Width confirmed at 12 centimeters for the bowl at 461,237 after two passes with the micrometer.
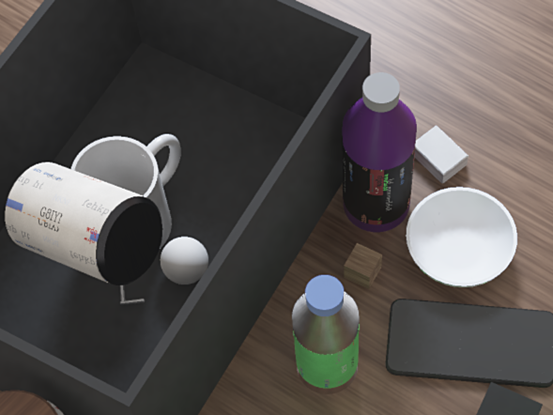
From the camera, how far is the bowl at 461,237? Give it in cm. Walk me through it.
Physical size = 12.0 cm (your figure)
Endpoints: (407, 237), (516, 237)
Size in pixels = 516 - 407 = 109 px
Focal length ≈ 1250 px
Depth = focal length · physical size / size in pixels = 1250 · 12.0 / 109 = 137.6 cm
